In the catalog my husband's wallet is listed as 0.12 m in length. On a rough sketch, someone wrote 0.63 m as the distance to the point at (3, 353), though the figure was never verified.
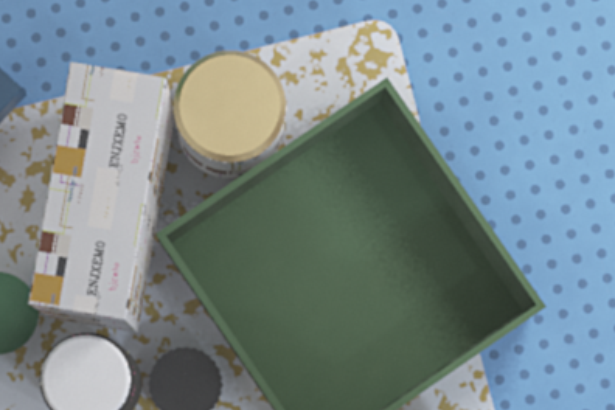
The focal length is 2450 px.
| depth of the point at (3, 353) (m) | 1.66 |
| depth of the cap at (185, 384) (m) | 1.68 |
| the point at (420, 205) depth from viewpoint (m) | 1.71 |
